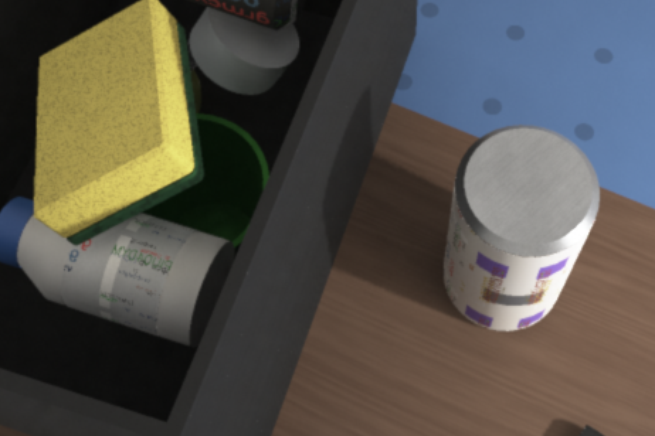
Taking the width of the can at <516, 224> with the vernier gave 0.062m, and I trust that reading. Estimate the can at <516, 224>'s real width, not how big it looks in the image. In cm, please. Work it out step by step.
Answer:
True size = 6.2 cm (your figure)
No estimate is needed, so the answer is 6.2 cm.
